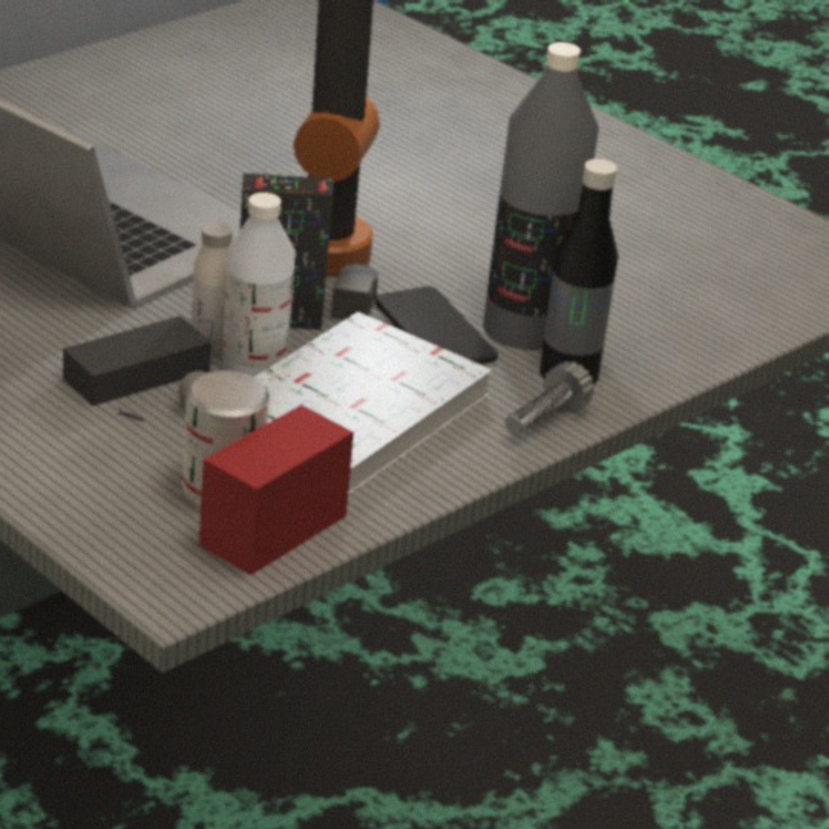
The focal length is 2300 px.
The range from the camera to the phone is 2.4 m.
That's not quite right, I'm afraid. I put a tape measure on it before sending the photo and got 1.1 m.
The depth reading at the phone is 1.1 m.
